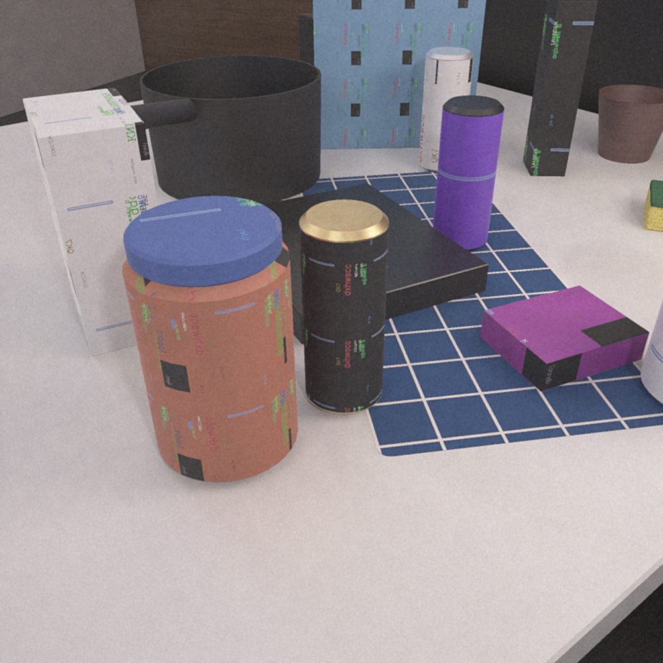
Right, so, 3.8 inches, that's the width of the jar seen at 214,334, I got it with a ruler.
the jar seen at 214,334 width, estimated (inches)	3.8
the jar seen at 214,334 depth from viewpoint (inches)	15.4
